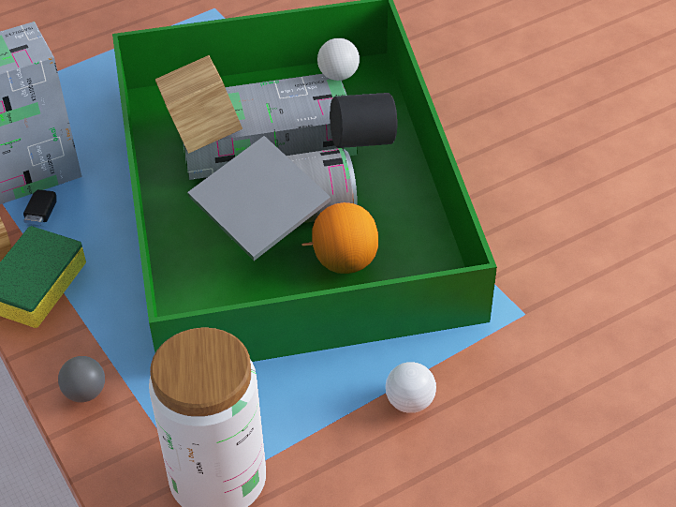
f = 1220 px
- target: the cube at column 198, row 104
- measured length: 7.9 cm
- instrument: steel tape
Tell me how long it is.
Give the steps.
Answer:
True size = 7.9 cm (as stated)
Answer: 7.9 cm
